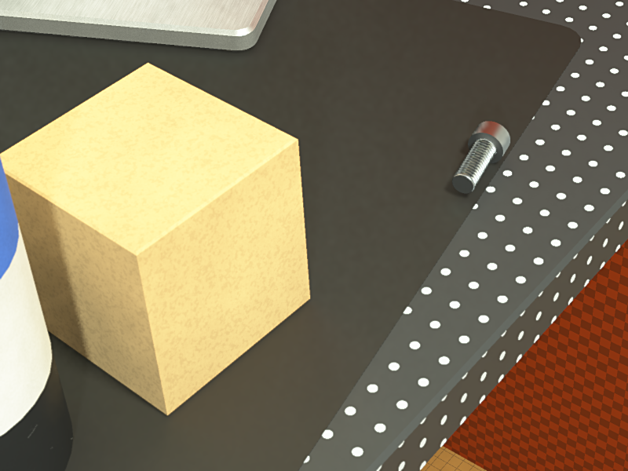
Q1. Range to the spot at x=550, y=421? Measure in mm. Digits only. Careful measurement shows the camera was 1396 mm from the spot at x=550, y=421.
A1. 1396

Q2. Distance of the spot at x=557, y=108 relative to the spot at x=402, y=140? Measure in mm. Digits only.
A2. 87

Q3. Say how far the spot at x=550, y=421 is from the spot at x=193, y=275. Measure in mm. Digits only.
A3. 939

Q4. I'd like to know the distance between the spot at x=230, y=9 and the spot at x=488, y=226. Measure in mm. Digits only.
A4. 225

